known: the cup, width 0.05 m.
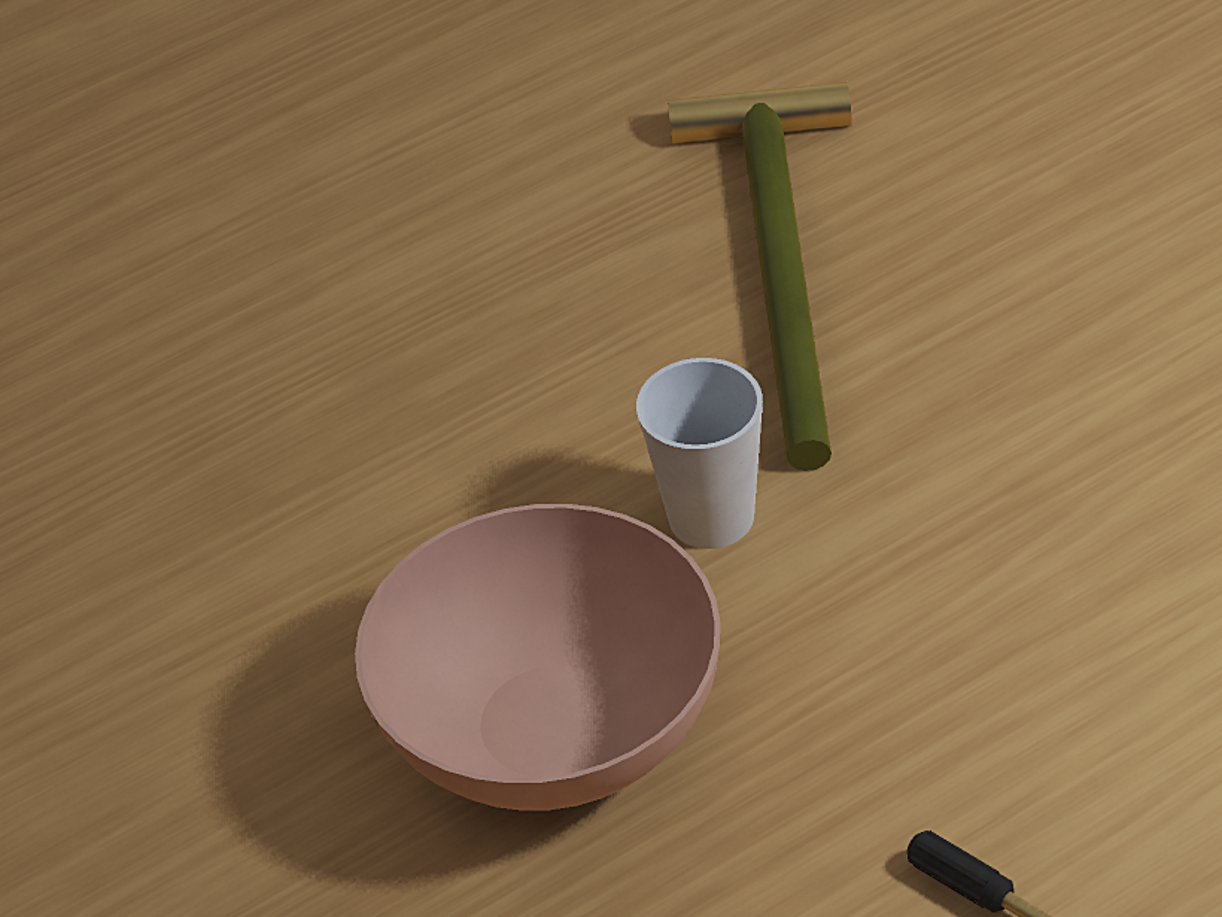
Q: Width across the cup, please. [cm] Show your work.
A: Actual size = 5.0 cm (your figure)
No estimate is needed, so the answer is 5.0 cm.
